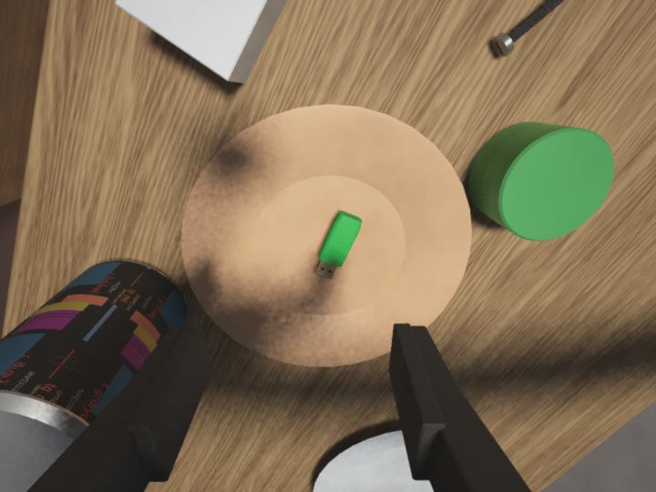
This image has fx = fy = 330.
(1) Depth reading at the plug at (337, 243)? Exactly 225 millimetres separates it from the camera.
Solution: 225 millimetres
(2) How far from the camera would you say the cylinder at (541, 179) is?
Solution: 187 millimetres
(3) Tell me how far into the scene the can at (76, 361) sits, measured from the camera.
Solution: 156 millimetres
